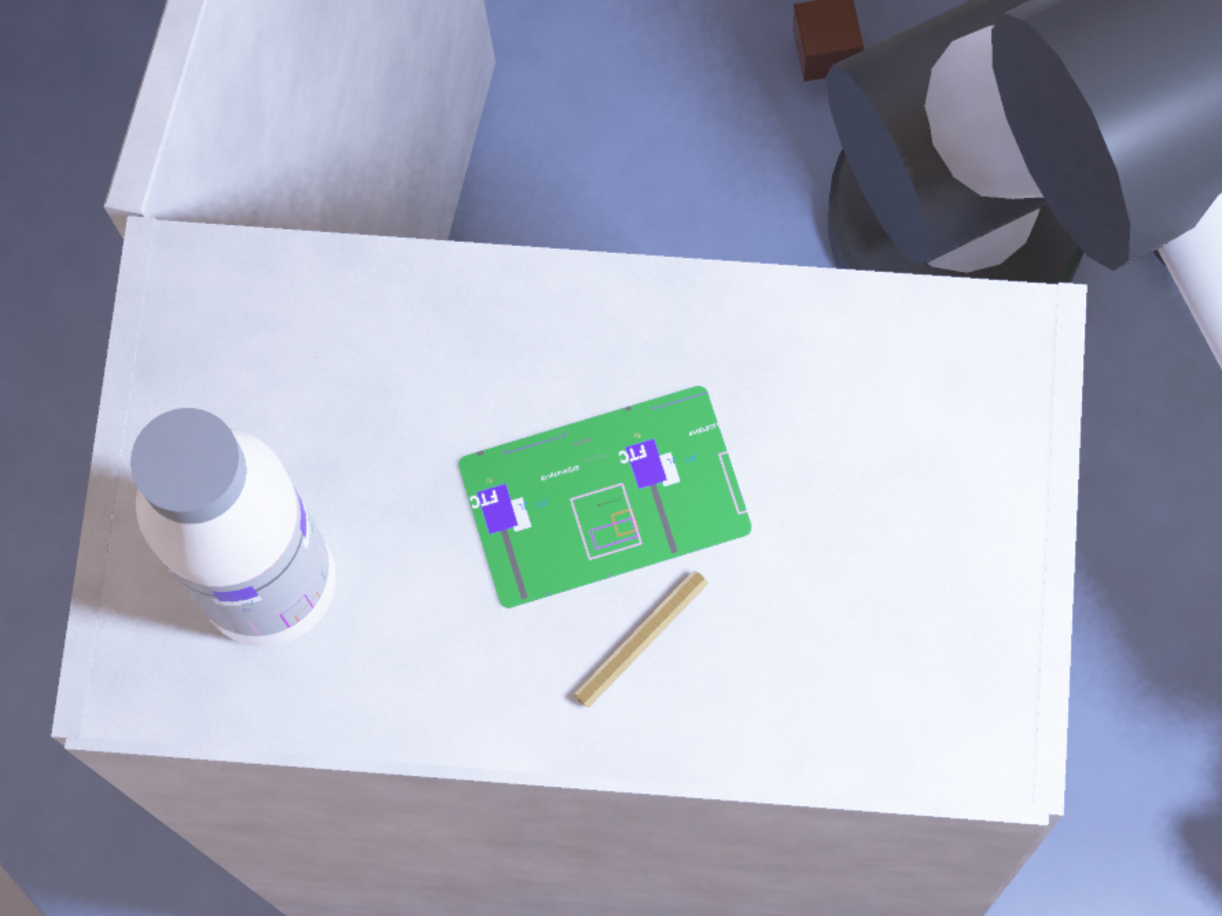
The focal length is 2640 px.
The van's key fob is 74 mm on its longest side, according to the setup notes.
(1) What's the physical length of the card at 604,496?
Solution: Around 86 mm long.
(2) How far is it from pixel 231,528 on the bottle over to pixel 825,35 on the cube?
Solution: 782 mm or so.
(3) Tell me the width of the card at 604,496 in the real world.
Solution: About 53 mm across.
